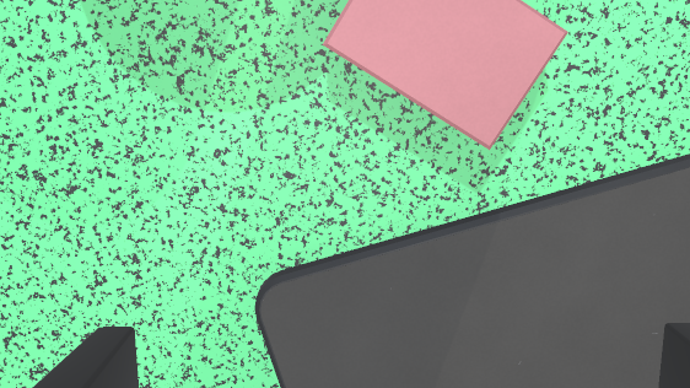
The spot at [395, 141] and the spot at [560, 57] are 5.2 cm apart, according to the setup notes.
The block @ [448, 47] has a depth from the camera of 15.9 cm.
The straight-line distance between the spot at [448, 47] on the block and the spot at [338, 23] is 2.8 cm.
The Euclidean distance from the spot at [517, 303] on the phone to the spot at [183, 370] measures 10.5 cm.
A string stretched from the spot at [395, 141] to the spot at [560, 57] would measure 5.2 cm.
